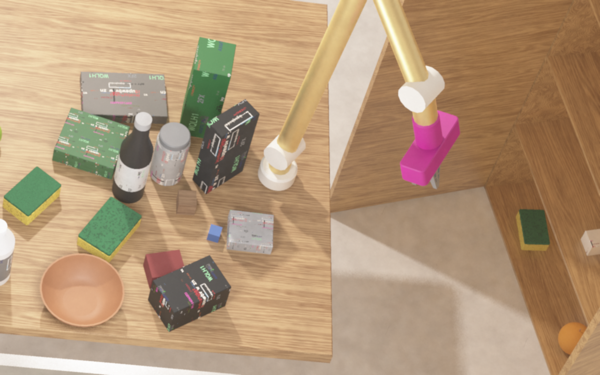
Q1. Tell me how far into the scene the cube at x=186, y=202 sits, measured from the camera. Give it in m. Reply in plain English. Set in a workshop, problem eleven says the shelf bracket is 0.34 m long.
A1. The camera is separated from the cube at x=186, y=202 by 3.85 m.

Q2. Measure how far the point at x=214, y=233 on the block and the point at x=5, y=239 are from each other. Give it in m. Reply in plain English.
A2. Measured point to point, the point at x=214, y=233 on the block and the point at x=5, y=239 are 0.42 m apart.

